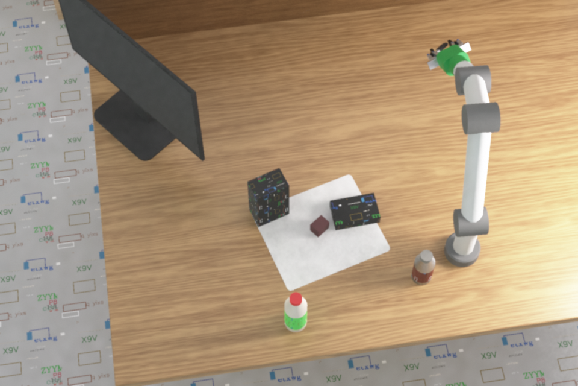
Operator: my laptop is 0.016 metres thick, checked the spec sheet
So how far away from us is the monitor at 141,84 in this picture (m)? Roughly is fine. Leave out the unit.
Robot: 2.8
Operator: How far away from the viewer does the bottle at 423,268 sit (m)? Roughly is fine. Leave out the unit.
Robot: 2.7
